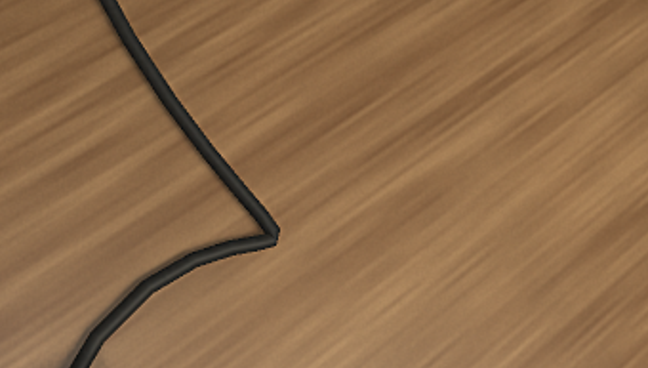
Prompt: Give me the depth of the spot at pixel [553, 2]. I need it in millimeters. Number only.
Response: 315

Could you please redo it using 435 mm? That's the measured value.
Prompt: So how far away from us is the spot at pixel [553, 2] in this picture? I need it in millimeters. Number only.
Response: 435

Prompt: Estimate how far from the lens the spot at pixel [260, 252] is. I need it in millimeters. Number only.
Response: 352

